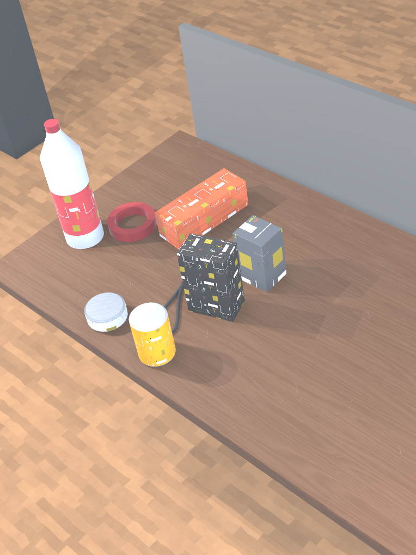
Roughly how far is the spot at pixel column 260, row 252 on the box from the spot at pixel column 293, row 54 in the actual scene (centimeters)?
211
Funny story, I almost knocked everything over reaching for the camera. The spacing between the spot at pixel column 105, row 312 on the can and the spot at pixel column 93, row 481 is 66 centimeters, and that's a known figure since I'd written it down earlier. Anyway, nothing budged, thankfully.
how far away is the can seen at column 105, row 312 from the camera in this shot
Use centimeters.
172
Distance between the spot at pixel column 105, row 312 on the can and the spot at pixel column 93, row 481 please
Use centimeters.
66
